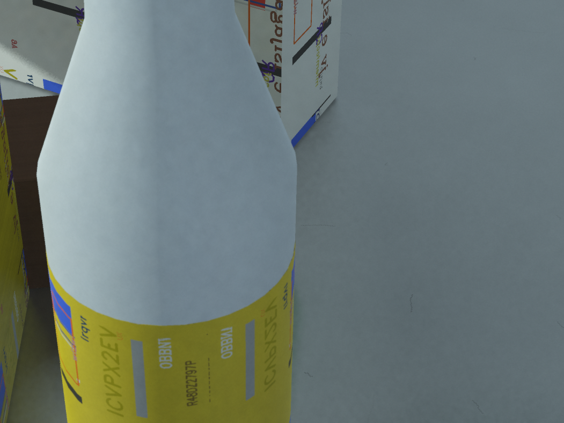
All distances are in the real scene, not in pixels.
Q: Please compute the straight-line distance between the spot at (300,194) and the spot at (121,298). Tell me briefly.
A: That's roughly 0.232 metres.
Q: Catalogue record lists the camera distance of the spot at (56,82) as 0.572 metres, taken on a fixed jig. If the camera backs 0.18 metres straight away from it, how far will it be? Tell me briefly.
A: That would be 0.752 metres.
